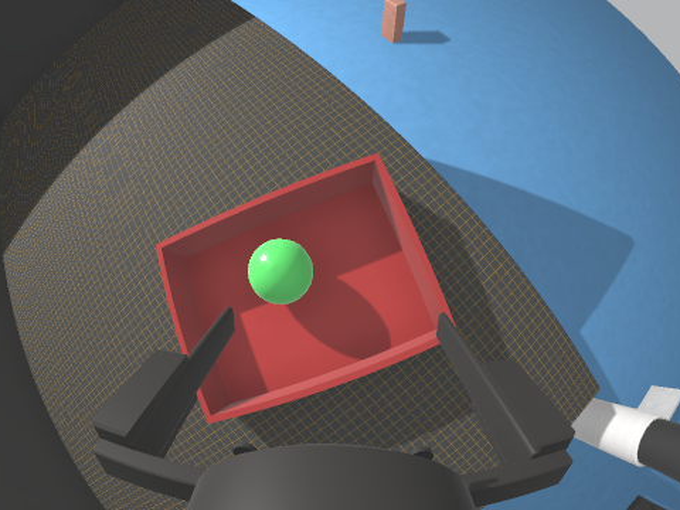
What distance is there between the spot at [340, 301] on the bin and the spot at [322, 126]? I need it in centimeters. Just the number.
22.7
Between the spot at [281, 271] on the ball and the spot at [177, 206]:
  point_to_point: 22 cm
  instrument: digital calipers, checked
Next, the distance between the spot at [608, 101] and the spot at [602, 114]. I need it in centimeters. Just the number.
21.9
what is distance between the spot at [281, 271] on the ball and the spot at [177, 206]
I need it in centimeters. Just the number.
22
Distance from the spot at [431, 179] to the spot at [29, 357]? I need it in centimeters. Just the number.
78.6
